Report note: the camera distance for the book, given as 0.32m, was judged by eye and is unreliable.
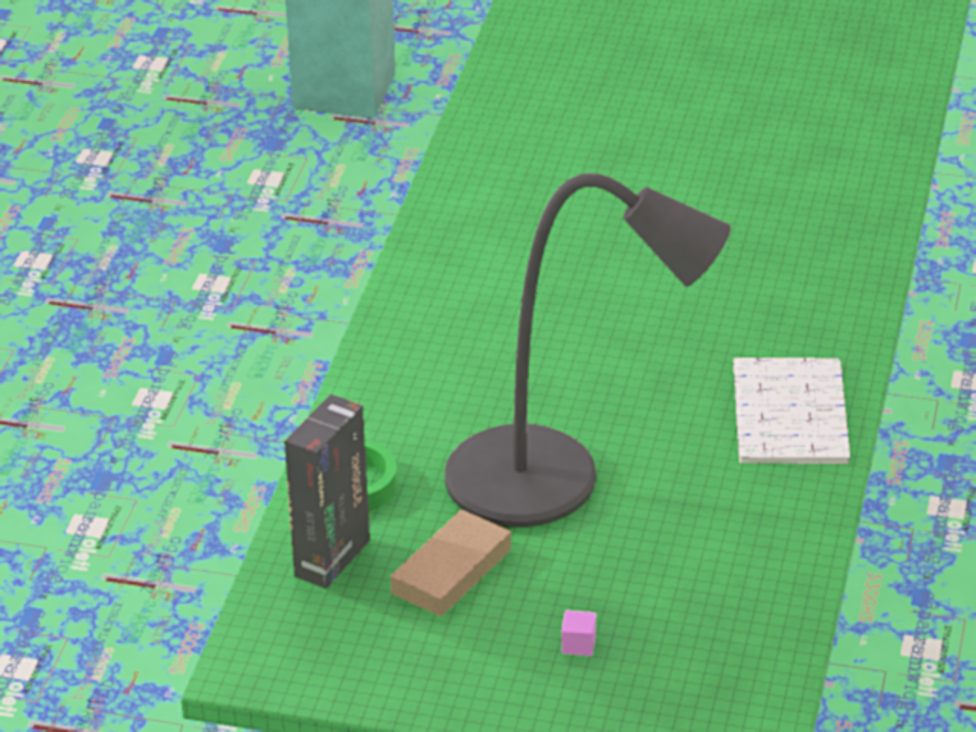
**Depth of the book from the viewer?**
Maybe 3.34m.

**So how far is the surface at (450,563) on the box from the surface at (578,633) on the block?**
Close to 0.17m.

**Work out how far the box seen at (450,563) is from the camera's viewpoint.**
3.13m from the camera.

